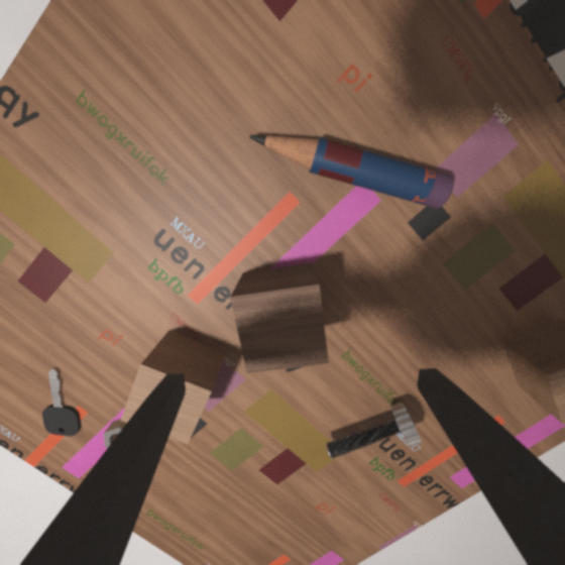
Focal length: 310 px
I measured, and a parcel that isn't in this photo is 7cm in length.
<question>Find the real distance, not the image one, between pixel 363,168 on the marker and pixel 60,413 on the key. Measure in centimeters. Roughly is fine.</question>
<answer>24cm.</answer>
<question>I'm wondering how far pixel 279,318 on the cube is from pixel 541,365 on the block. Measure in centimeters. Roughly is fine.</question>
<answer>14cm.</answer>
